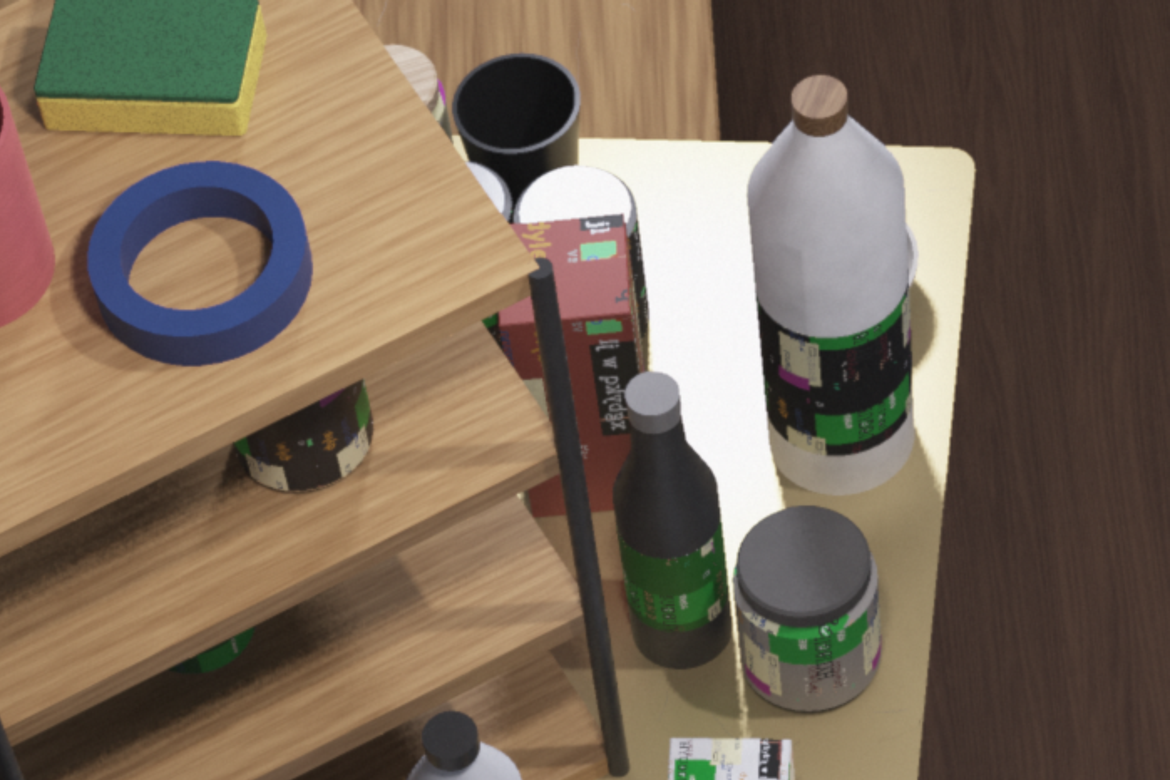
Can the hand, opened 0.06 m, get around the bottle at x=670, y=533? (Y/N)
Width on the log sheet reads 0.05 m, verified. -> Y.
